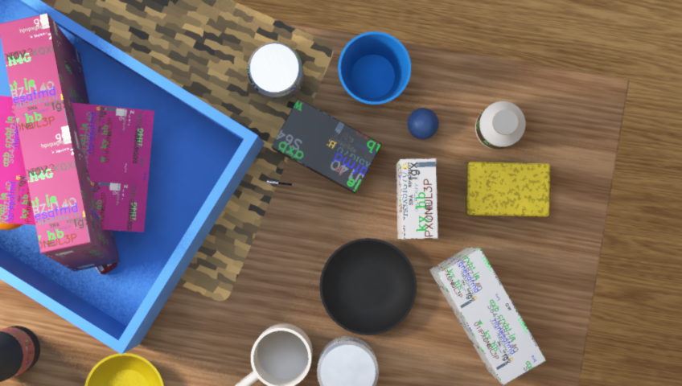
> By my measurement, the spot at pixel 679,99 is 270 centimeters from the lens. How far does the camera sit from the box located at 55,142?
173 centimeters
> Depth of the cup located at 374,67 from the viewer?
195 centimeters
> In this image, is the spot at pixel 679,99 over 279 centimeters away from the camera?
no
